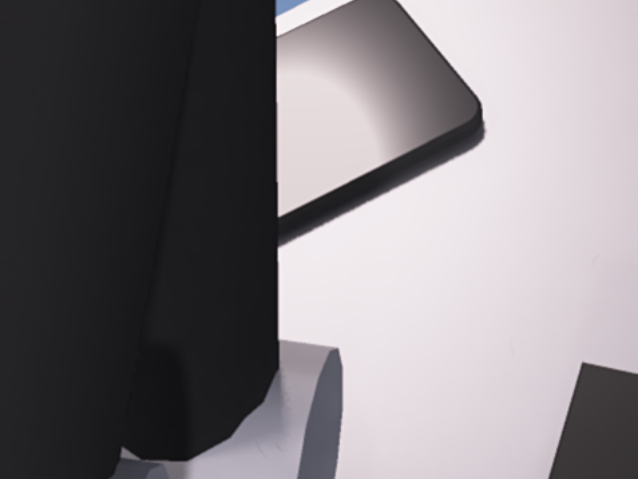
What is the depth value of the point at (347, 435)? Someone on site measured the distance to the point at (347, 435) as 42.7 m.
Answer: That 42.7 m doesn't fit this picture. I'd estimate 42.7 inches.
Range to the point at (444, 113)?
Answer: 45.6 inches
